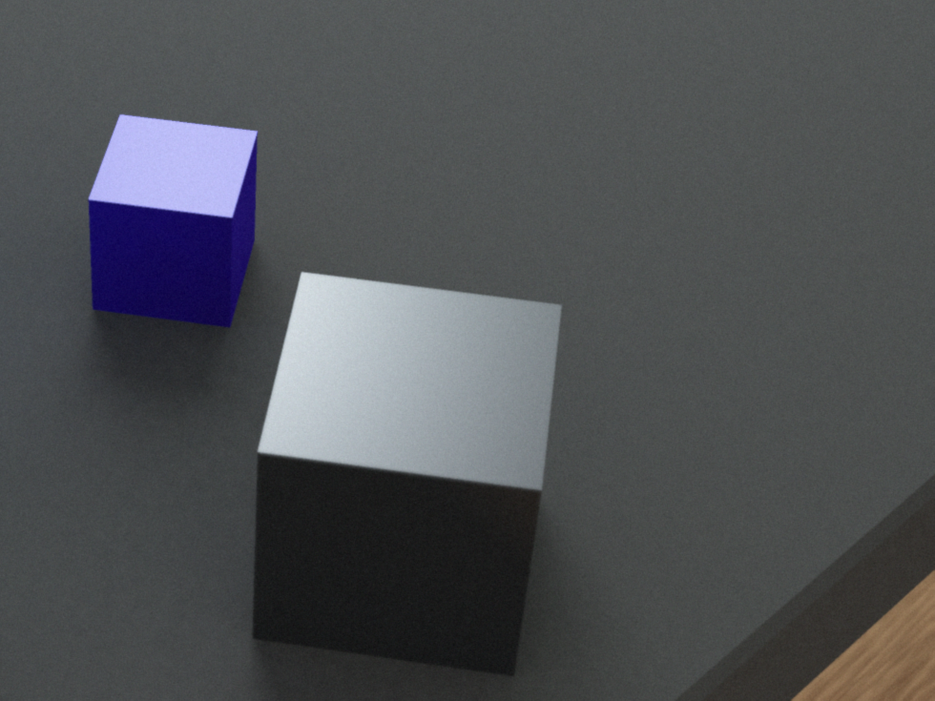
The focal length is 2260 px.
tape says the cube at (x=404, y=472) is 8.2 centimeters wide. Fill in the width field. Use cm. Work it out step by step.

Actual span = 8.2 cm (as stated)
No estimate is needed, so the answer is 8.2 cm.
